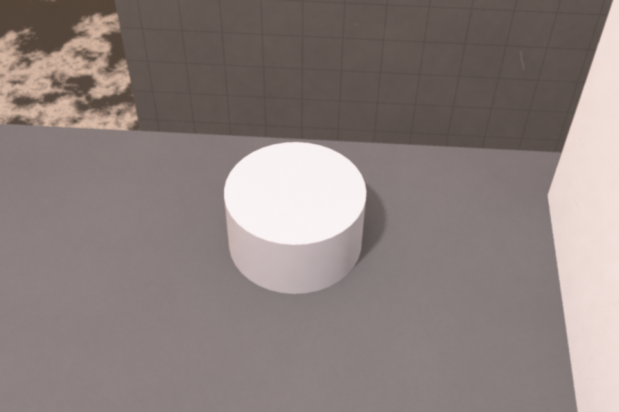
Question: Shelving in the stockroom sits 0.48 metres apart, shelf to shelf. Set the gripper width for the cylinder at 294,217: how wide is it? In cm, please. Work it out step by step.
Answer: Depth ≈ 21.1 cm
Endpoints: (226, 217), (363, 217)
Size in pixels = 363 − 226 = 137 px
Focal length ≈ 800 px
True size = depth × size in pixels / focal length = 21.1 × 137 / 800 = 3.6 cm
